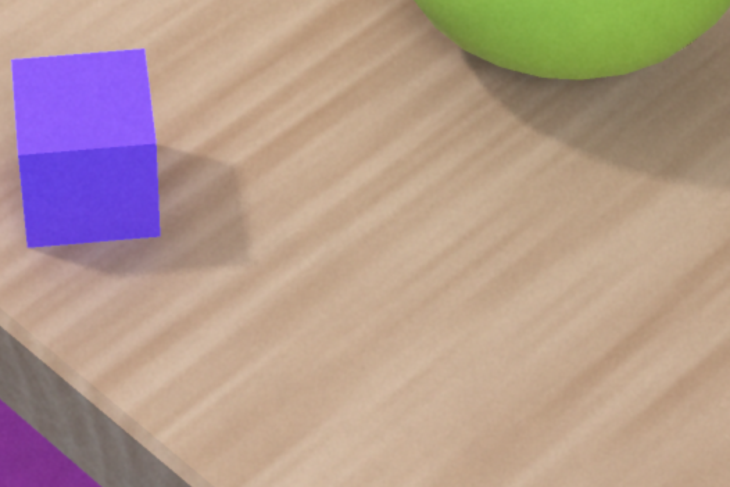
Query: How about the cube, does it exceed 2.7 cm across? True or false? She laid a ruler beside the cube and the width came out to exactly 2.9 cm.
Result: True
